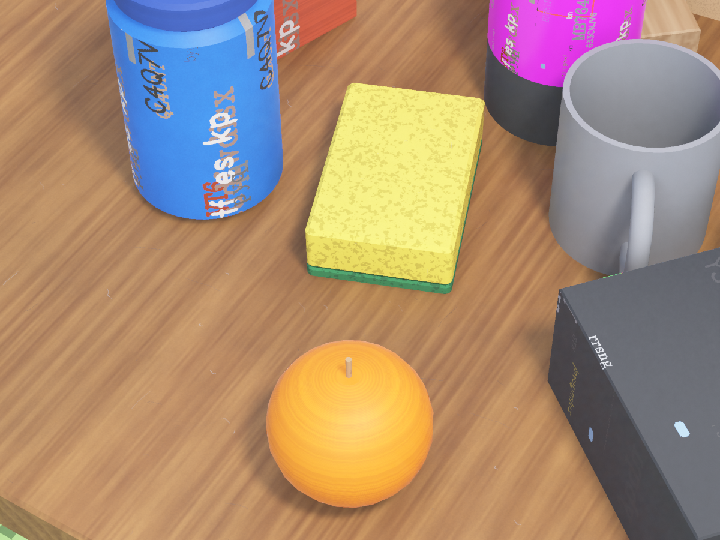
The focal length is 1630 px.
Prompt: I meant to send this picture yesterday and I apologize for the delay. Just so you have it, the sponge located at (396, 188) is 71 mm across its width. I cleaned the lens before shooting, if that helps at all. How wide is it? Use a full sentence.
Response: The sponge located at (396, 188) measures 71 mm across.

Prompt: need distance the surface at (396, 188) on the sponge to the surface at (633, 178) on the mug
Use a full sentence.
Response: The direct distance between the surface at (396, 188) on the sponge and the surface at (633, 178) on the mug works out to 115 mm.

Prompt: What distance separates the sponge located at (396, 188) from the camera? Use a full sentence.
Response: The camera is separated from the sponge located at (396, 188) by 765 mm.

